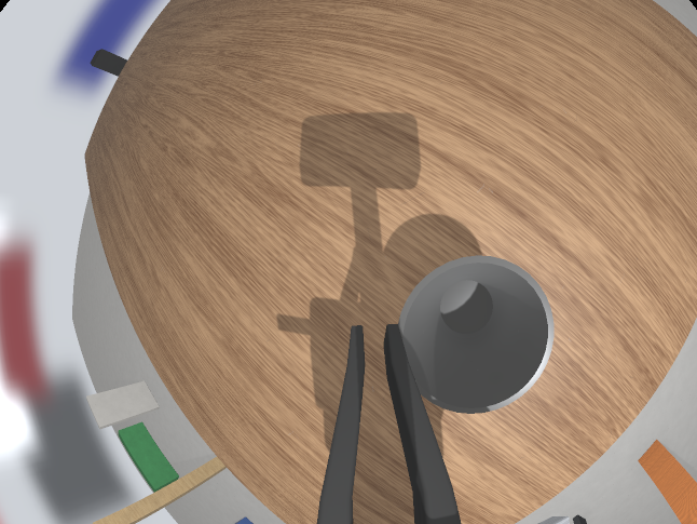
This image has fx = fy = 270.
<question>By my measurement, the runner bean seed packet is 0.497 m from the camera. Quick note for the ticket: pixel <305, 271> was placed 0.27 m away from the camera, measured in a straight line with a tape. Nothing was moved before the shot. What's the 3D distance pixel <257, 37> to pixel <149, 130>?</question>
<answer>0.334 m</answer>
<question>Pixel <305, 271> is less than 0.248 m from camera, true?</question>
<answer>Nope</answer>
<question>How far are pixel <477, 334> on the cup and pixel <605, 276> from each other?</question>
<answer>0.135 m</answer>
